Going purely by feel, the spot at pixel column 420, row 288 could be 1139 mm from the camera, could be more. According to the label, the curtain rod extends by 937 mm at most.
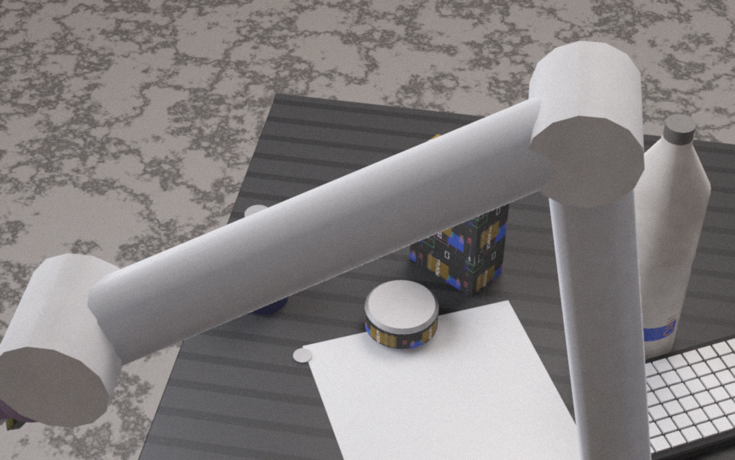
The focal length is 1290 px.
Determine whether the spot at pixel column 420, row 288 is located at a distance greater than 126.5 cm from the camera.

yes

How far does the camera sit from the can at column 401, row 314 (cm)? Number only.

146.4

